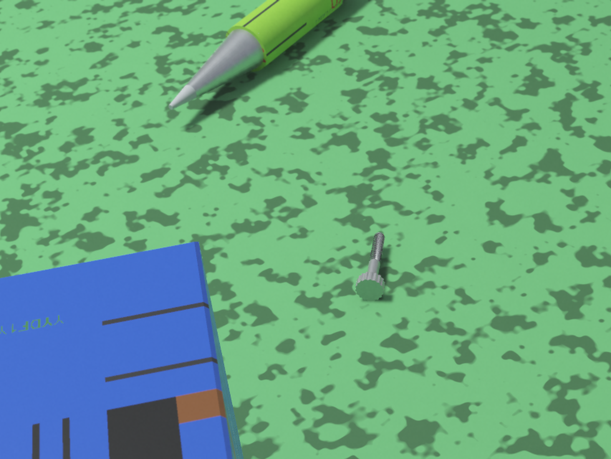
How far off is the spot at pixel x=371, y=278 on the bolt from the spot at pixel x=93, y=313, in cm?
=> 11.1 centimeters.
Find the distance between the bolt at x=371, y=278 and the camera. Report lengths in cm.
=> 32 centimeters.
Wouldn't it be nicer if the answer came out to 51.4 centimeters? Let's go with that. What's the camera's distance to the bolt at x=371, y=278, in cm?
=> 32 centimeters.
